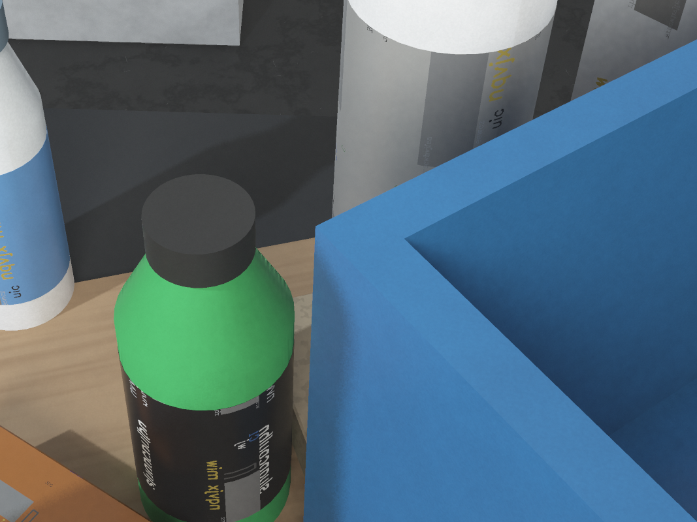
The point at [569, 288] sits 325 mm from the camera.
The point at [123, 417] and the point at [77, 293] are 64 mm apart.
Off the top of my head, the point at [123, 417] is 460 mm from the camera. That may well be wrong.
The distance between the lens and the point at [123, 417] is 425 mm.
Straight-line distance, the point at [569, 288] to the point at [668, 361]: 107 mm.
